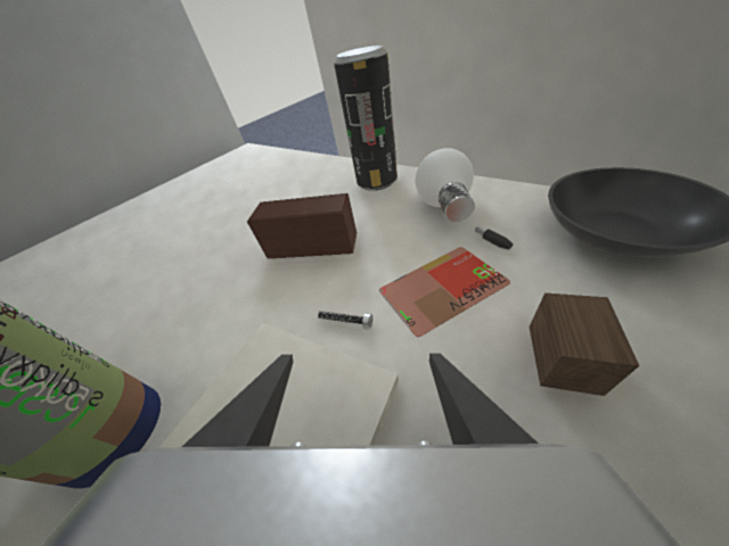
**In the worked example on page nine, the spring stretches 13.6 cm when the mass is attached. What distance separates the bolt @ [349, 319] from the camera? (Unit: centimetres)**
19.4

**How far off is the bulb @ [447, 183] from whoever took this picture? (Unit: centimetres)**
24.1

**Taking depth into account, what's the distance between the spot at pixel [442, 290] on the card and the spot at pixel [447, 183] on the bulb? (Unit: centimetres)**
10

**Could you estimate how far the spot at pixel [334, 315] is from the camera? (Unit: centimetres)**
19.7

